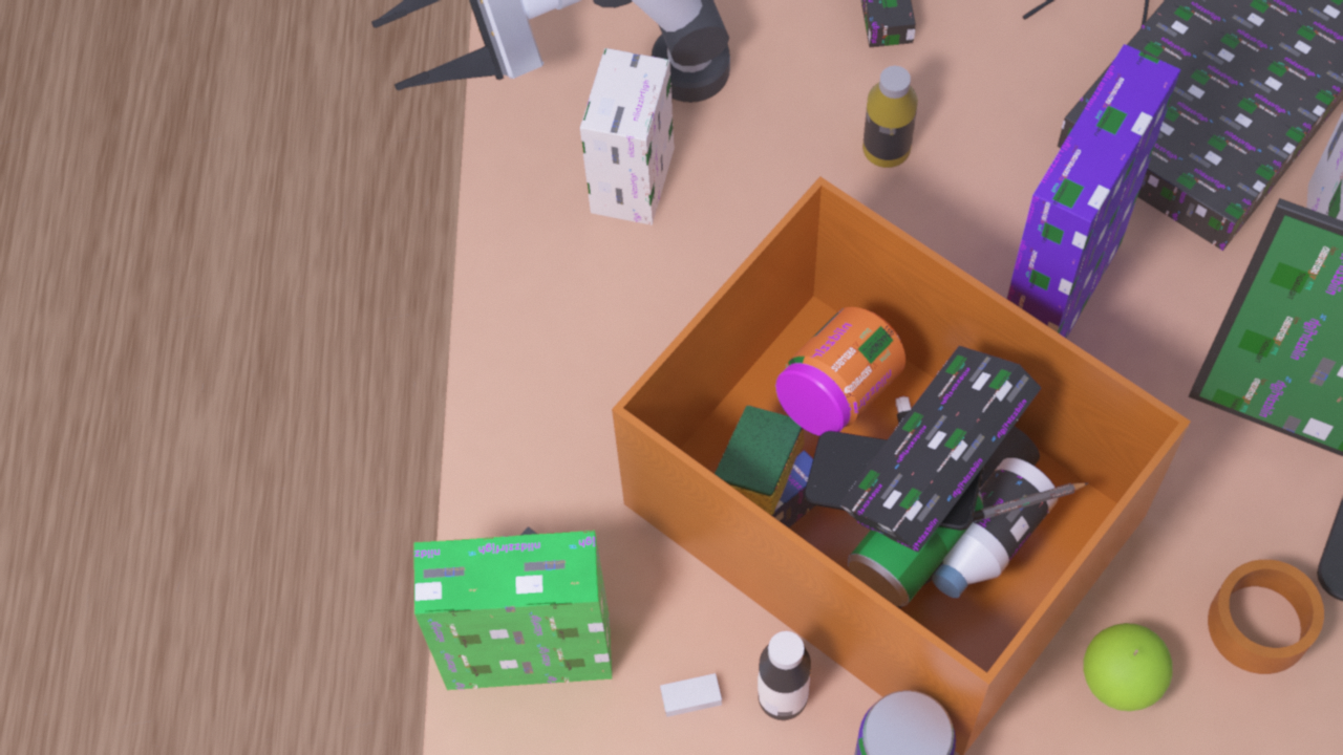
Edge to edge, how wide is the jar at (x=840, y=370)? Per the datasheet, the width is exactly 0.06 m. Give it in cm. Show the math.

True size = 6.0 cm, as given
Answer: 6.0 cm
